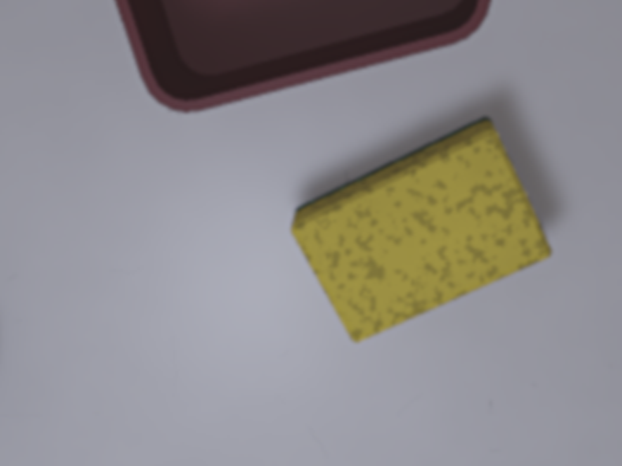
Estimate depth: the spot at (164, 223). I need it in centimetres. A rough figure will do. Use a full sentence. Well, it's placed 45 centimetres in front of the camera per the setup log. The distance from the camera to the spot at (164, 223) is 45 centimetres.
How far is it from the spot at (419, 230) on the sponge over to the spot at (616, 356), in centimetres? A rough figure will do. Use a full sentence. In the real scene, the spot at (419, 230) on the sponge and the spot at (616, 356) are separated by 12 centimetres, point to point.
